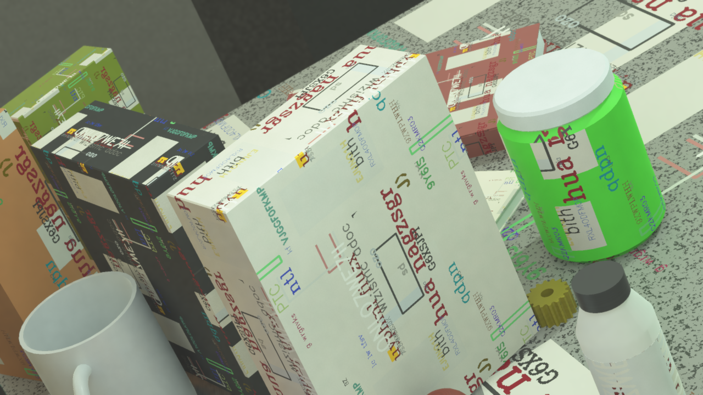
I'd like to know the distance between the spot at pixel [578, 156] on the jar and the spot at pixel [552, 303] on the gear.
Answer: Roughly 9.5cm in a straight line.
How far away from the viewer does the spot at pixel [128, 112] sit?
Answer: Somewhere near 118.4cm.
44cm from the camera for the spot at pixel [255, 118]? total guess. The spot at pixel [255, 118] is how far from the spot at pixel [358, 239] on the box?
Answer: Somewhere around 55.1cm.
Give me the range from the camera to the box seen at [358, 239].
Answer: It's 101.5cm away.
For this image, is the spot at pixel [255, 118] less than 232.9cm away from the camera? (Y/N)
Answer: Y
